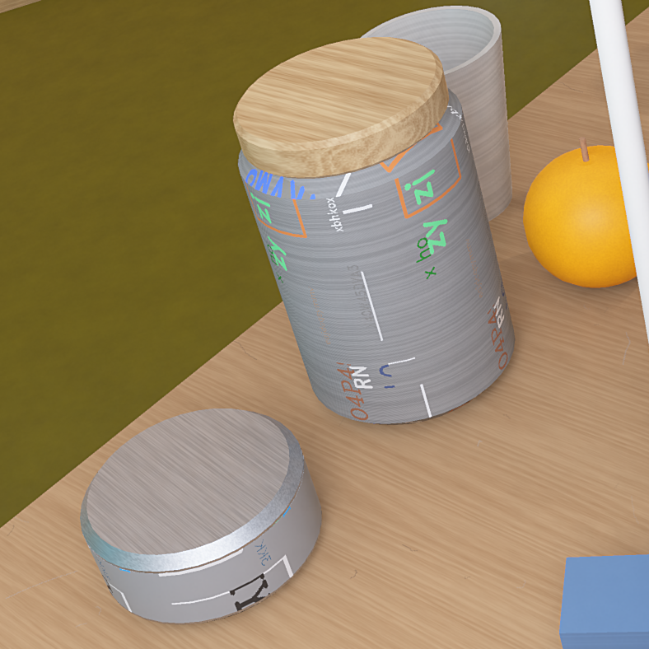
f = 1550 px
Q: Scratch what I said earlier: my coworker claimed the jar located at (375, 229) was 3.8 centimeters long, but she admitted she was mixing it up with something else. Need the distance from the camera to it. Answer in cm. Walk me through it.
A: Actual span ≈ 14.8 cm
Opposite edges: (320, 47), (442, 415)
Span in pixels = sqrt((442 - 320)^2 + (415 - 47)^2) = 388 px
Distance from the camera = focal length * actual span / span in pixels = 1550 * 14.8 / 388 = 59.1 cm
